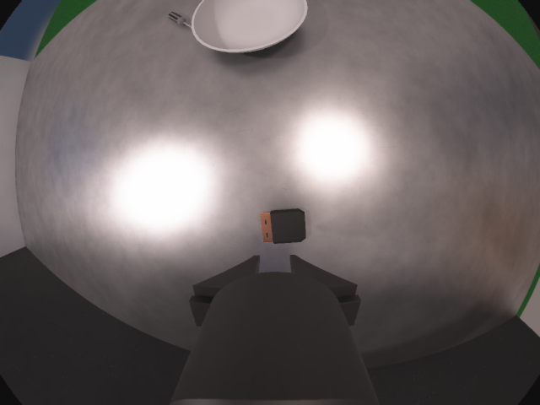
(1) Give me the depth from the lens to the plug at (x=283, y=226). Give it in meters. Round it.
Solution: approx. 0.21 meters
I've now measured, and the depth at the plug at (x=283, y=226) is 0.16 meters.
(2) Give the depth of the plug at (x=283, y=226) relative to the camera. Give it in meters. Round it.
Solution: 0.16 meters
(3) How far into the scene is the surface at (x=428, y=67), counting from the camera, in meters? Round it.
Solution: approx. 0.12 meters
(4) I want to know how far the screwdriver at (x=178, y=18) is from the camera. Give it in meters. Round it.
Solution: approx. 0.13 meters
